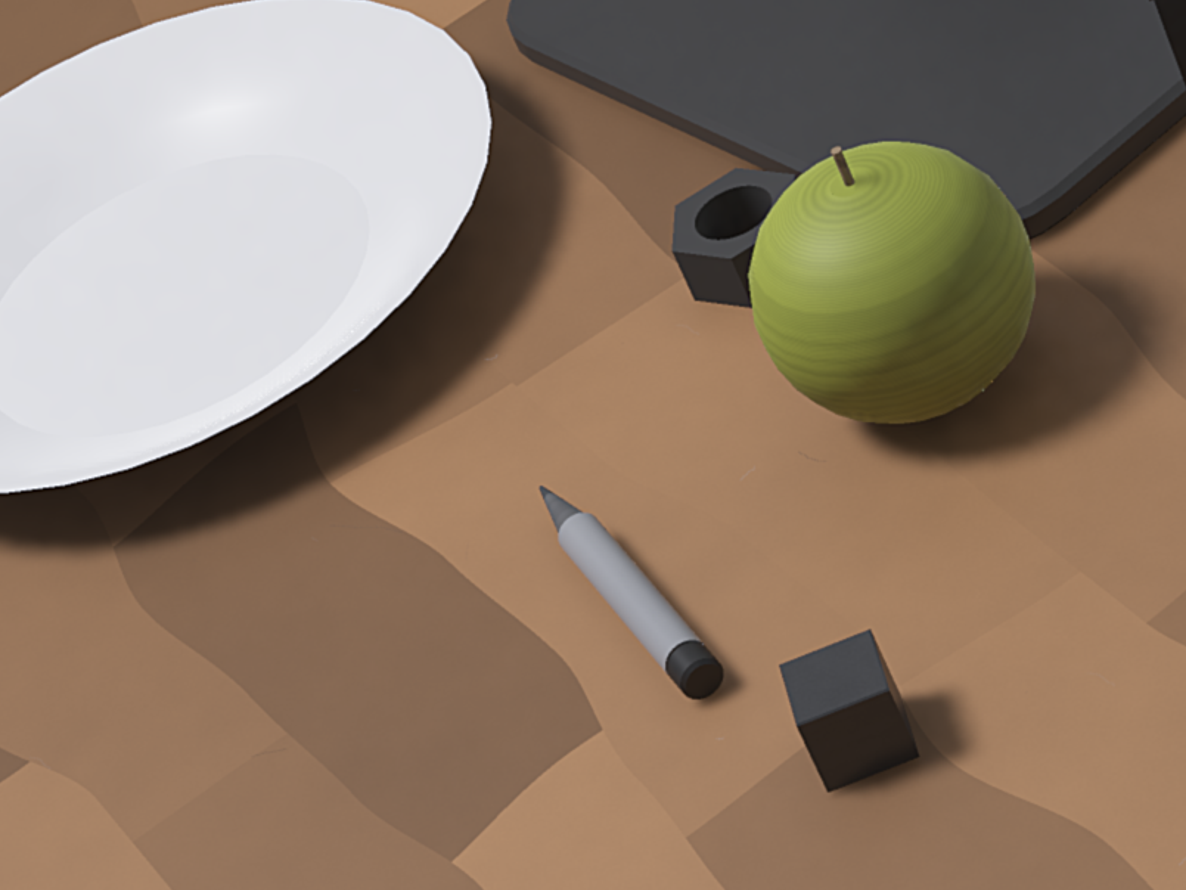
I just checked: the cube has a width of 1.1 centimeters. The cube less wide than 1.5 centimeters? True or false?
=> True
